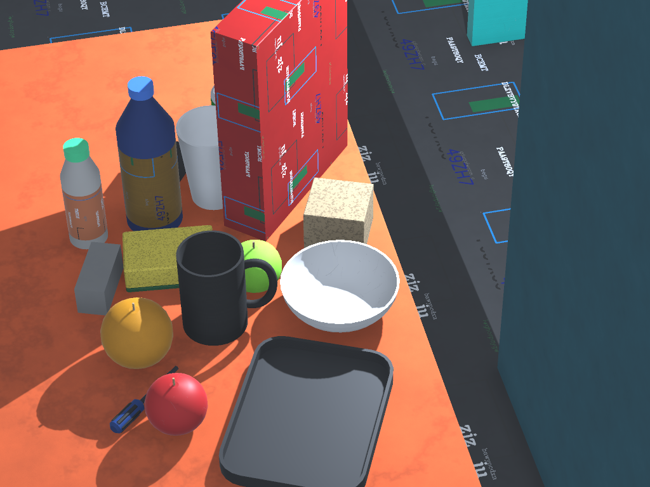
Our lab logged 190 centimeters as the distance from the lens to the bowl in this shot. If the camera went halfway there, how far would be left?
95 centimeters.

